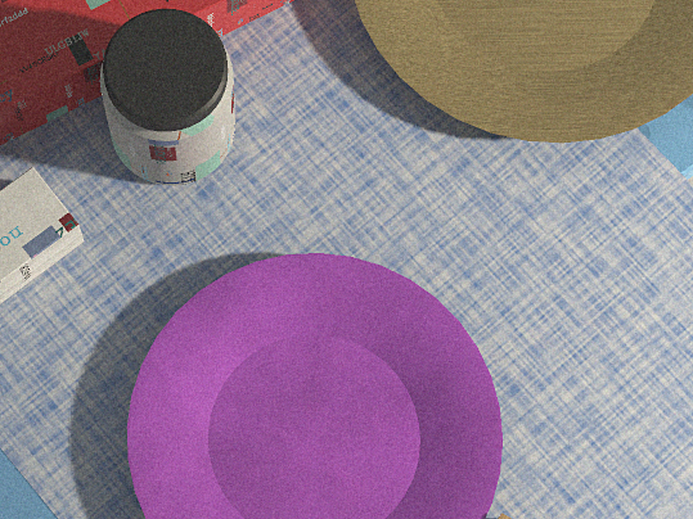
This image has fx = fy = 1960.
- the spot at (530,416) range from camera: 111.9 centimetres
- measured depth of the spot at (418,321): 111.7 centimetres
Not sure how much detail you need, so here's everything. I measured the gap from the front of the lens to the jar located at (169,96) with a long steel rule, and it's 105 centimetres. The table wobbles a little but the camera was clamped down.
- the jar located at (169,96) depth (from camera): 105 centimetres
